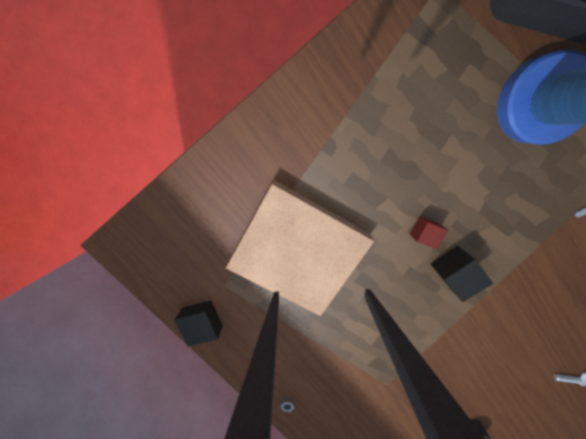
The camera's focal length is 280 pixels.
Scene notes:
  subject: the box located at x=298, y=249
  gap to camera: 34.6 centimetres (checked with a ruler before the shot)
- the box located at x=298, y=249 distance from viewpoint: 34.6 centimetres
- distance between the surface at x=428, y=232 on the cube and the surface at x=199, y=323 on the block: 31.6 centimetres
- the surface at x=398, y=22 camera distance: 29.1 centimetres
